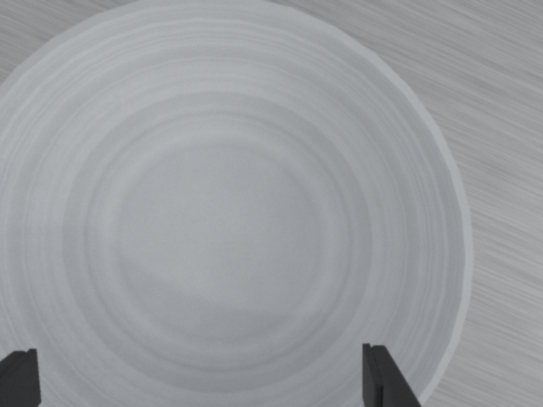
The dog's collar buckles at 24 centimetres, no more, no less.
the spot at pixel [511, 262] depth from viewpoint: 26.3 centimetres.
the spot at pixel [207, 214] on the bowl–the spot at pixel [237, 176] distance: 1.9 centimetres.
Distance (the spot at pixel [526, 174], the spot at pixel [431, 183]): 5.4 centimetres.
